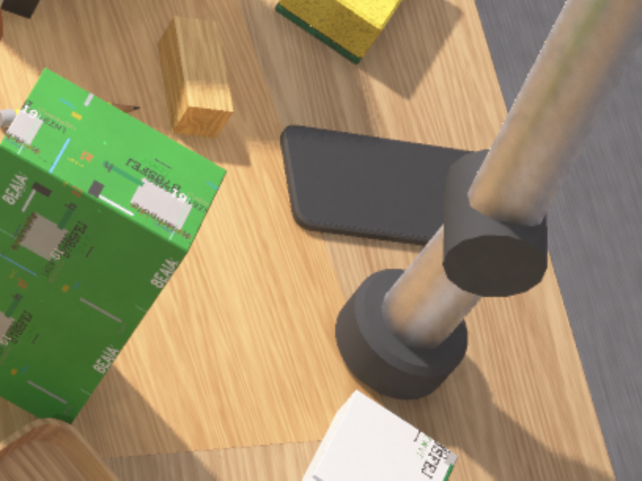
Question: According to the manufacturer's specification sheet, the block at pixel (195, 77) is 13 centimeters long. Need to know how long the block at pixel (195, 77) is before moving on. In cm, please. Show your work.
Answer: Actual size: about 13.0 cm (from the question)
There's nothing to calculate: the length is 13.0 cm.
